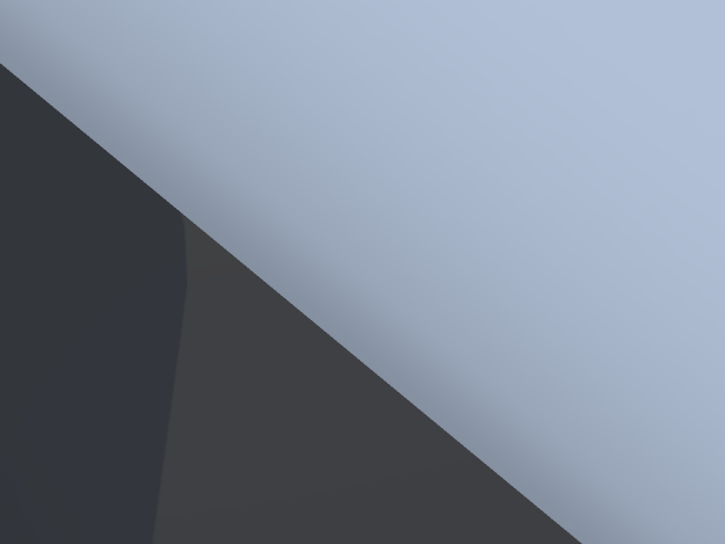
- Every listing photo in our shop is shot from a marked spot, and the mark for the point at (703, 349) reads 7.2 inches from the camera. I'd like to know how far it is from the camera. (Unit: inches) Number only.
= 7.2
